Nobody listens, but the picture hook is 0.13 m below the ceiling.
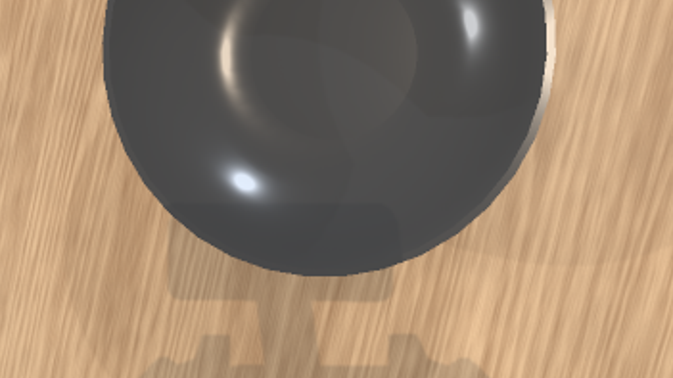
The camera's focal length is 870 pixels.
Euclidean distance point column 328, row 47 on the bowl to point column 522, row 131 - 0.09 m
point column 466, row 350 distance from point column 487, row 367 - 0.01 m
